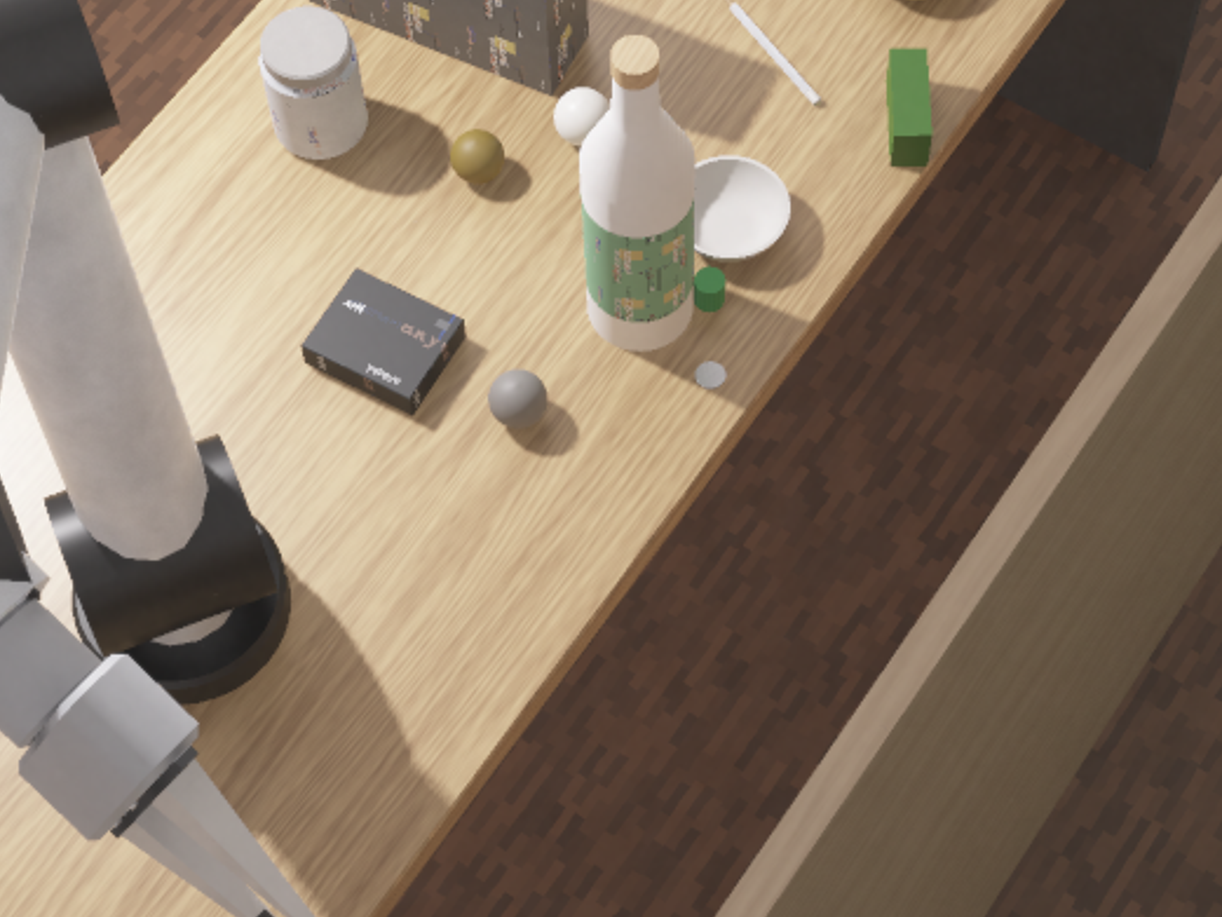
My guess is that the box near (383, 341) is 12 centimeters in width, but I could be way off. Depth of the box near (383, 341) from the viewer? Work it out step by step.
Actual size ≈ 9.5 cm
Opposite edges: (326, 312), (441, 369)
Size in pixels = √((441 − 326)² + (369 − 312)²) = 128 px
Focal length ≈ 2690 px
Distance from the camera = focal length × actual size / size in pixels = 2690 × 9.5 / 128 = 199.6 cm
